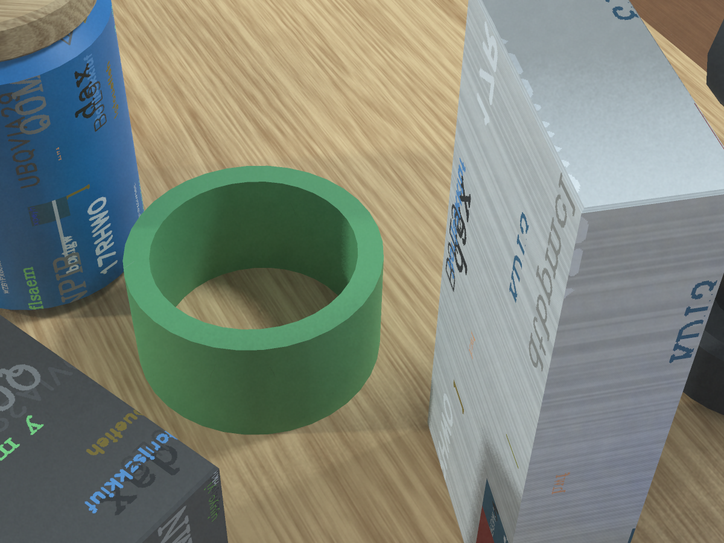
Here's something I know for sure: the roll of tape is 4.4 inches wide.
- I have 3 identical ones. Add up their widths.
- That comes to 13.2 inches.
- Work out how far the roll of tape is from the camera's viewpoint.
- It's 23.3 inches away.
